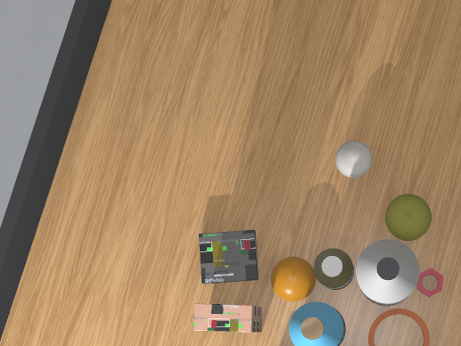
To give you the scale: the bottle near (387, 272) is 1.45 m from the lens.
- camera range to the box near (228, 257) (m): 1.67
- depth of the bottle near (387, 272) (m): 1.45
